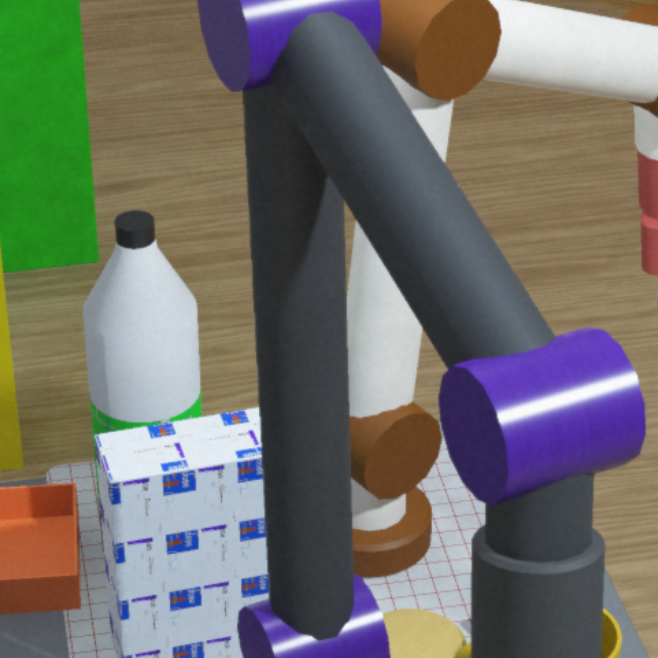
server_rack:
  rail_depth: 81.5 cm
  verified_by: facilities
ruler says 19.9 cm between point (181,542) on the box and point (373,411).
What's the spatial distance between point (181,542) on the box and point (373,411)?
19.9 cm

